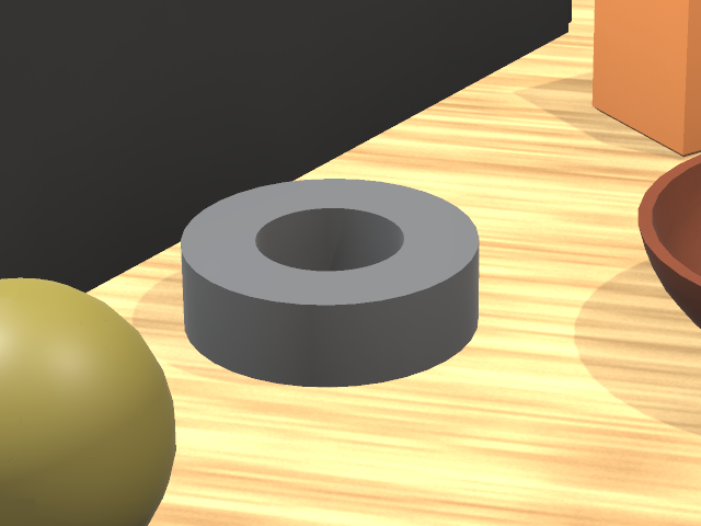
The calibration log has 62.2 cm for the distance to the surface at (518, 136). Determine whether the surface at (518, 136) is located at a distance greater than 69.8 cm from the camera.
no
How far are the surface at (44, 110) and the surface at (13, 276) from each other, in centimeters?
3.2 cm
